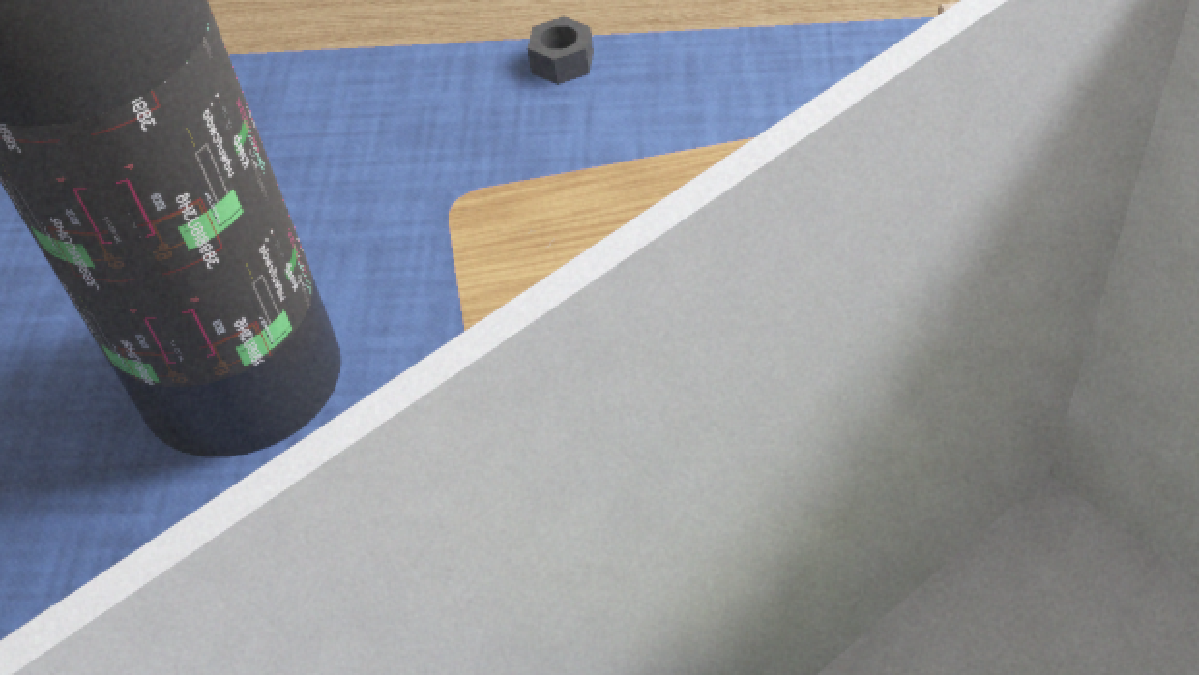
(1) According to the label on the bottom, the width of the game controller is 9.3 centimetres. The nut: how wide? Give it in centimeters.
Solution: About 2.7 centimeters.
